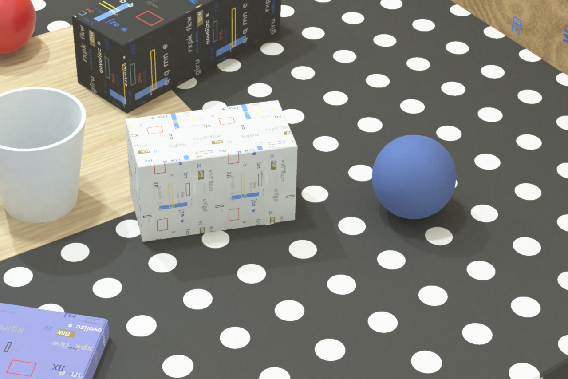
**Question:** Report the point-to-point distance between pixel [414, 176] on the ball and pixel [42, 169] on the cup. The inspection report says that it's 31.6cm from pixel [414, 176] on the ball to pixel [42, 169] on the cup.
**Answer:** Using the given value, 31.6cm.

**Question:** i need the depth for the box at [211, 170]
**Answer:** It's 112.6cm away.

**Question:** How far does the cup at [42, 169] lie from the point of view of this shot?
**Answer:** 112.7cm from the camera.

